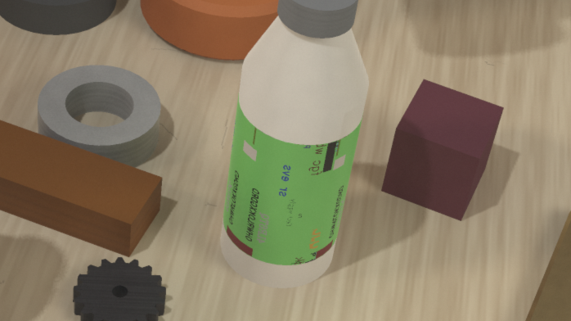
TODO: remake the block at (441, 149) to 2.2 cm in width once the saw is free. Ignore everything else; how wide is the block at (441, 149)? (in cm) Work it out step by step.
Distance from the camera ≈ 61.0 cm
Opposite edges: (395, 133), (485, 165)
Apparent size = sqrt((485 - 395)^2 + (165 - 133)^2) = 96 px
Focal length ≈ 1340 px
Physical size = distance from the camera * apparent size / focal length = 61.0 * 96 / 1340 = 4.4 cm
